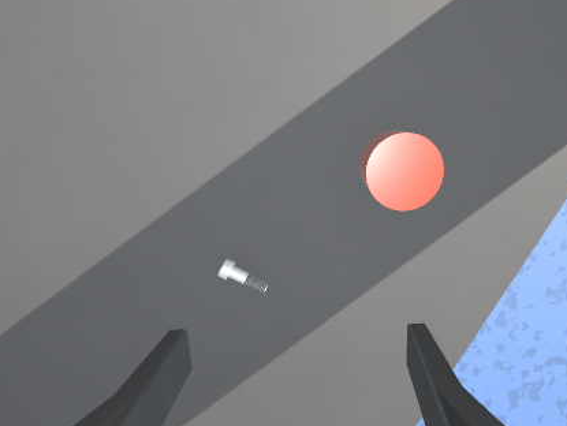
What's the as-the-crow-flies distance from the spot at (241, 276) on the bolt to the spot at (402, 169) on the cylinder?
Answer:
9 cm
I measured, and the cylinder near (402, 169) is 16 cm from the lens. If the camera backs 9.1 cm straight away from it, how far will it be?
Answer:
25.1 cm
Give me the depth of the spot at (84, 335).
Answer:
21.2 cm
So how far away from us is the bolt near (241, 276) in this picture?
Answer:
19.1 cm
